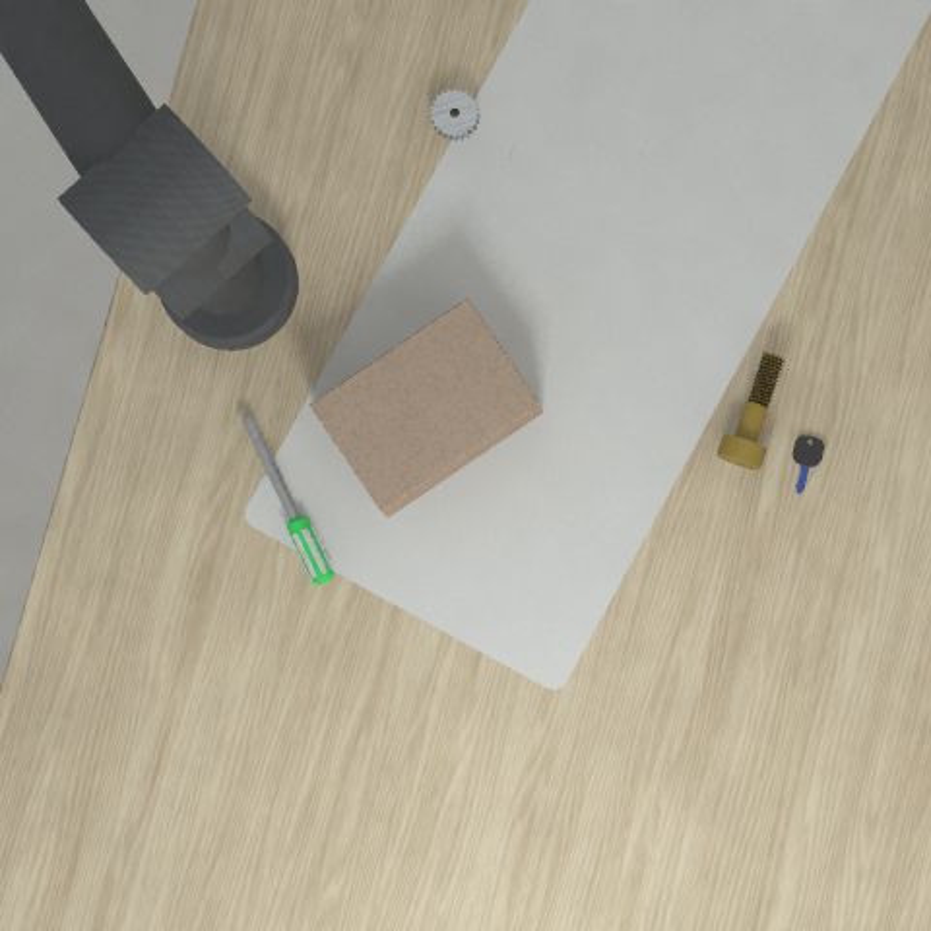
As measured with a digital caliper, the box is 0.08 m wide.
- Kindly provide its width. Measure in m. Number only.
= 0.08
